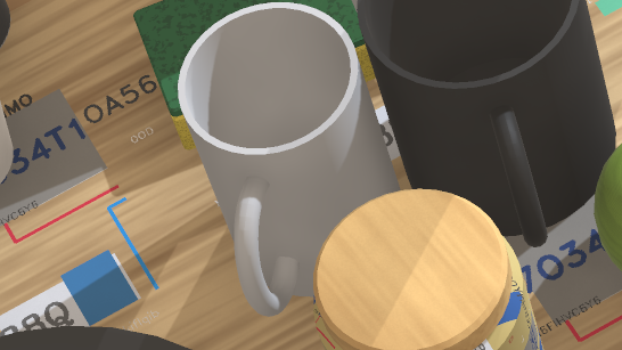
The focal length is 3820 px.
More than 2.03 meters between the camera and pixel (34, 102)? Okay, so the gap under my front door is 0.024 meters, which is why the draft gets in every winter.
no
